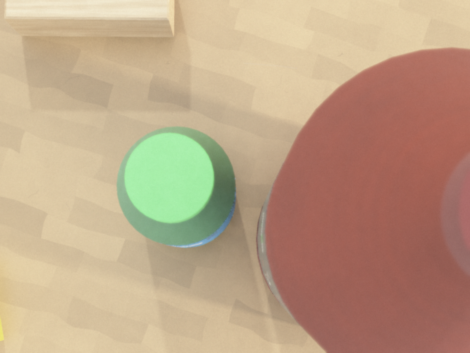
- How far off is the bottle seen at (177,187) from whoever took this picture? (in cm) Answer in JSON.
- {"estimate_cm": 35.9}
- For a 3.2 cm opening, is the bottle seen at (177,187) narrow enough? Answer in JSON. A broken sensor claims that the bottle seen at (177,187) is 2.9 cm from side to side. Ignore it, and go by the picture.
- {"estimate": false}
